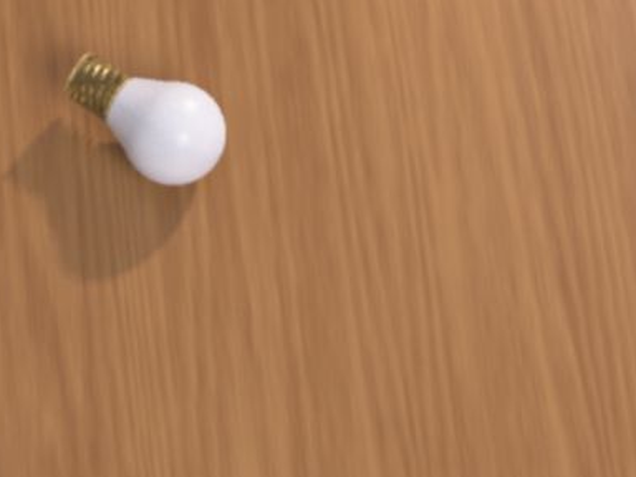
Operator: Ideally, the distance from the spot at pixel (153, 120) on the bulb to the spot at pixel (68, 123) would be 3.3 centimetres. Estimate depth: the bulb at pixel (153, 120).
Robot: about 94.2 centimetres
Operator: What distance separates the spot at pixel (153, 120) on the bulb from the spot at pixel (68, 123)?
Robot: about 4.3 centimetres
